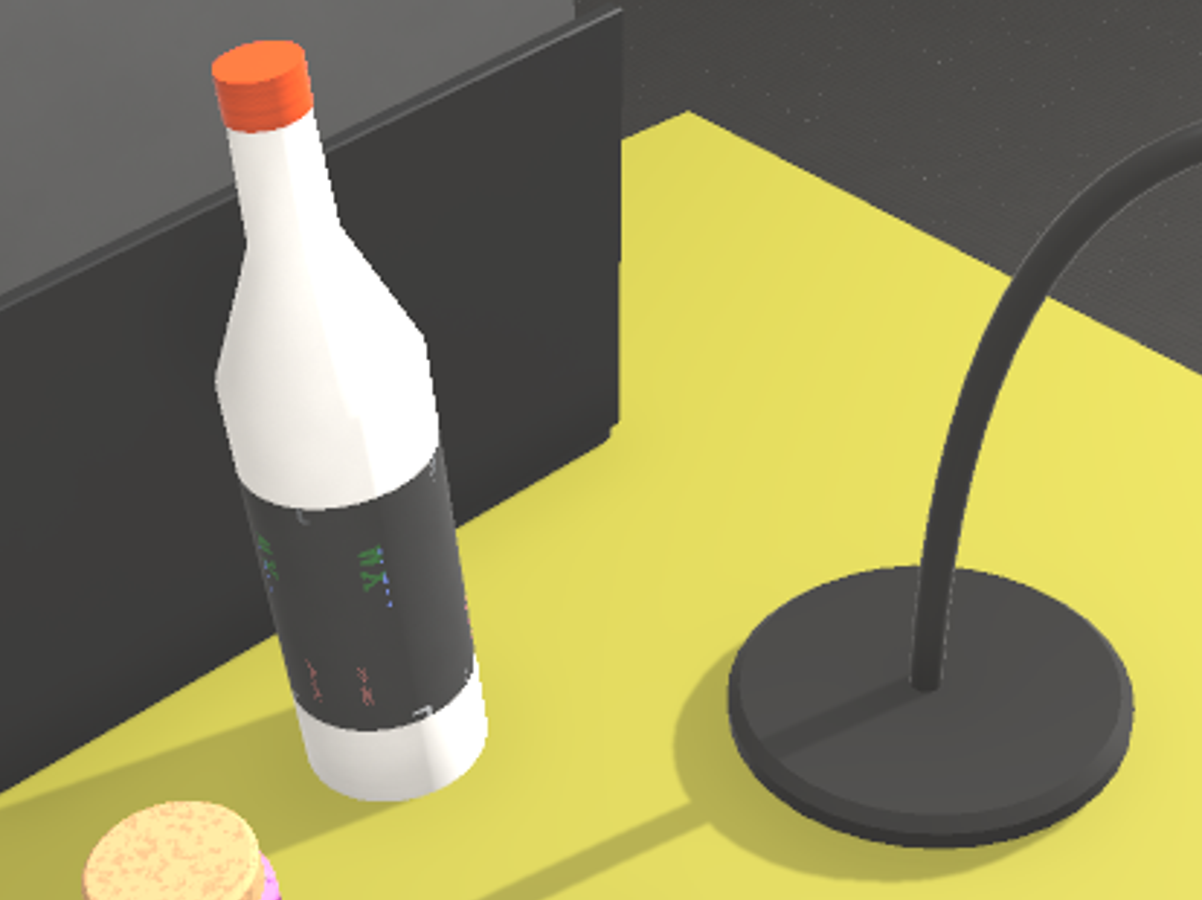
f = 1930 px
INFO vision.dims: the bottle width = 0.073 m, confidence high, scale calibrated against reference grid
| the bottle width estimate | 0.073 m |
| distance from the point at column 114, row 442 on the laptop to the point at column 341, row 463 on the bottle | 0.116 m |
